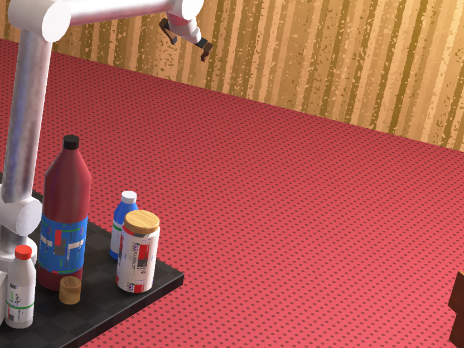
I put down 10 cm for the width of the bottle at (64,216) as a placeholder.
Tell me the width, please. 9 cm.
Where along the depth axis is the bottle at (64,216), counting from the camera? 213 cm.
